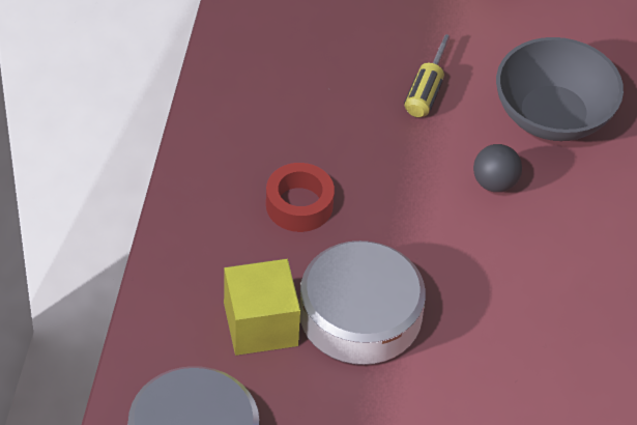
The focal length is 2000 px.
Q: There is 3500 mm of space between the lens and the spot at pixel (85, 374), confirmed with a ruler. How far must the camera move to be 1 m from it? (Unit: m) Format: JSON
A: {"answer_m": 2.5}
